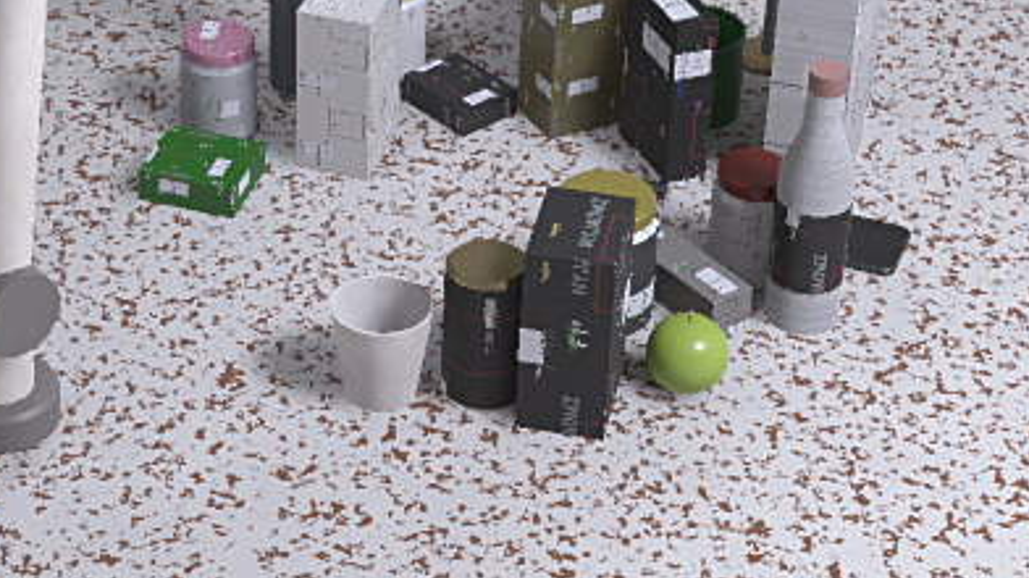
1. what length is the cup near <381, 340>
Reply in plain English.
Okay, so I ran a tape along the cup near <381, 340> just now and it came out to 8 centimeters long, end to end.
8 centimeters, as you mentioned.
